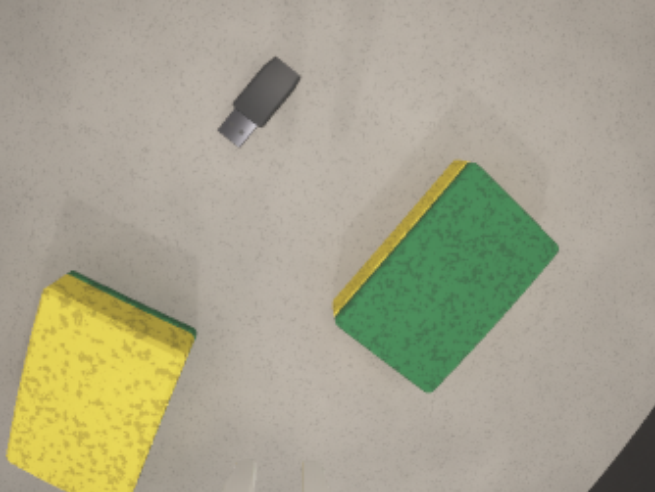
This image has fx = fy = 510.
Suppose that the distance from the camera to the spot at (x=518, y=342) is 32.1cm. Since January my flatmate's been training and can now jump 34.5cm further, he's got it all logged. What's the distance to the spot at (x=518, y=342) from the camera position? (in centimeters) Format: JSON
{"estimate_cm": 32.1}
